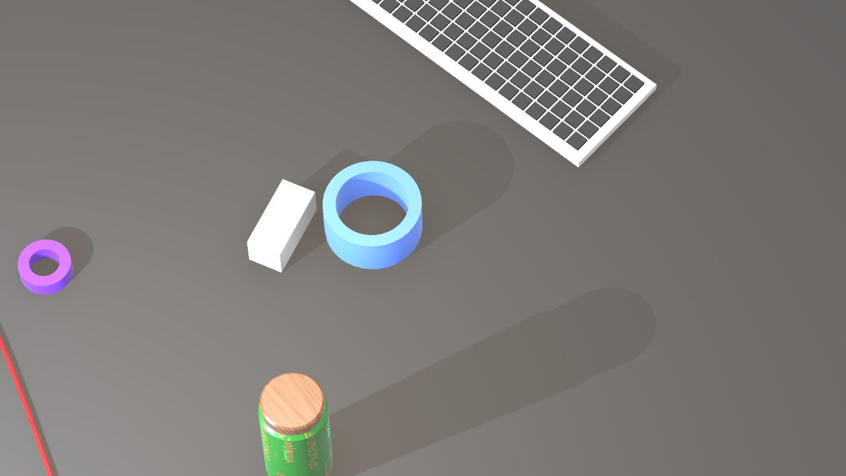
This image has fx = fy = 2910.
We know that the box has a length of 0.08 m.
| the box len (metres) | 0.08 |
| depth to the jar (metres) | 2.44 |
